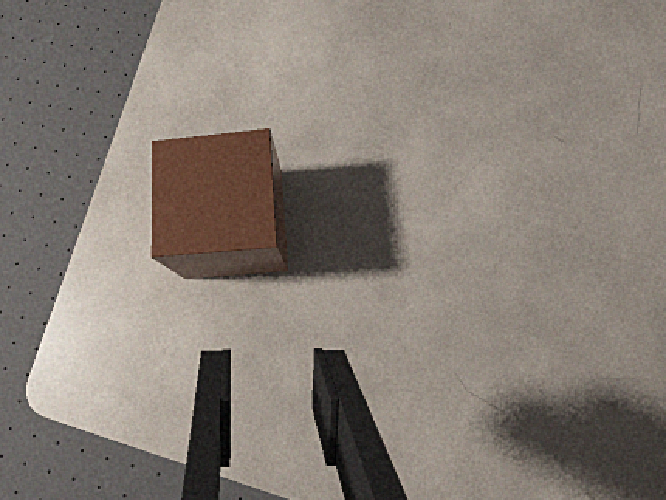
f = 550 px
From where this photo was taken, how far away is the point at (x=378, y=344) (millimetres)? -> 233 millimeters
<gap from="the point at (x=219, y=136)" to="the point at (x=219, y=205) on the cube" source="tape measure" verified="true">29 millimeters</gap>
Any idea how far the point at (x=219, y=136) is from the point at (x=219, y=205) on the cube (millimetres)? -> 29 millimeters
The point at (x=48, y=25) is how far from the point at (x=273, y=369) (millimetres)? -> 229 millimeters
